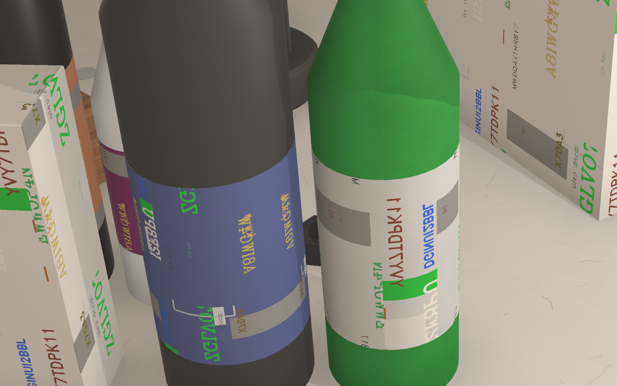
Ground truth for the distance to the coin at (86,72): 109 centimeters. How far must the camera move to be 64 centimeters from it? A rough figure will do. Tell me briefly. That comes to 45 centimeters.
